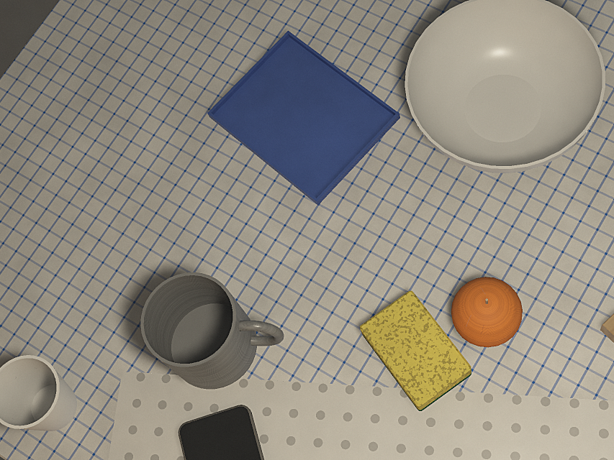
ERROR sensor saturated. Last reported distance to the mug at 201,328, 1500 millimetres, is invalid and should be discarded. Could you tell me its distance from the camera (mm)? 1082 millimetres.
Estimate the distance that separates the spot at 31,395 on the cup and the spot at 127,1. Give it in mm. 474 millimetres.
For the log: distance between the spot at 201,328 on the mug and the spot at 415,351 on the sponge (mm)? 224 millimetres.
